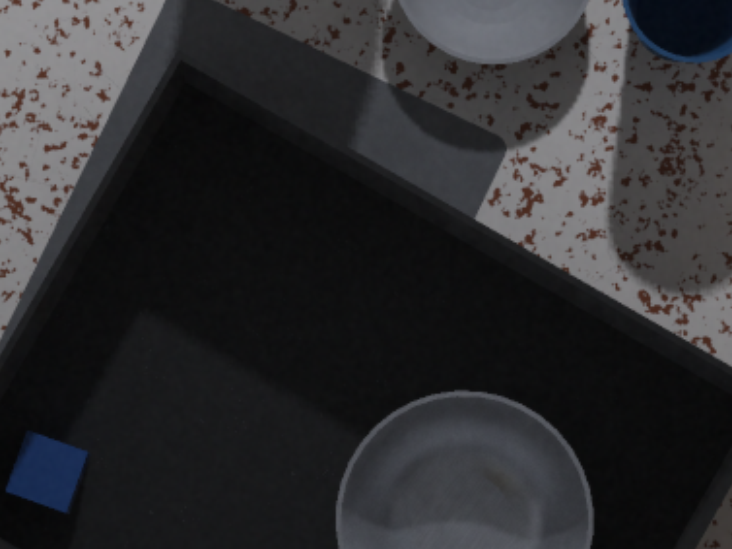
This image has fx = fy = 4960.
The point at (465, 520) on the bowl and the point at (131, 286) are 24cm apart.
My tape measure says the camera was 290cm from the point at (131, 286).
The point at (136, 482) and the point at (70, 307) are 11cm apart.
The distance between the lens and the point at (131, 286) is 290cm.
